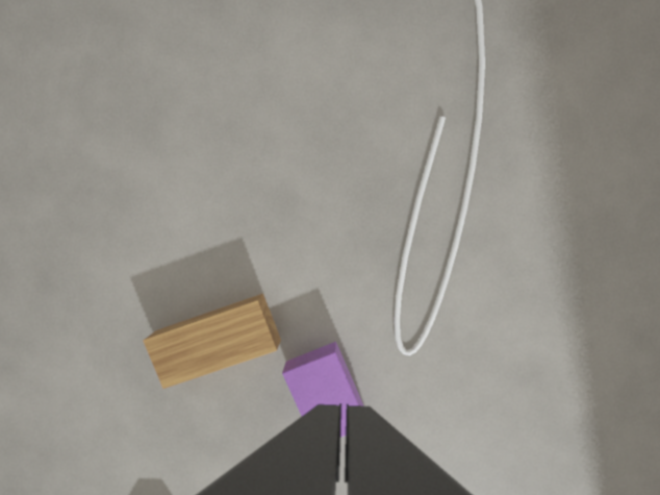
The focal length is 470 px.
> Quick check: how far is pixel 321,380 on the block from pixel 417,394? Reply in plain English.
About 0.063 m, straight-line.
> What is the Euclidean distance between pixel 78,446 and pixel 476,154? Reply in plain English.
Approximately 0.302 m.
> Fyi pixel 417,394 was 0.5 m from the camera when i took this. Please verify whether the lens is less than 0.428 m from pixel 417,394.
no
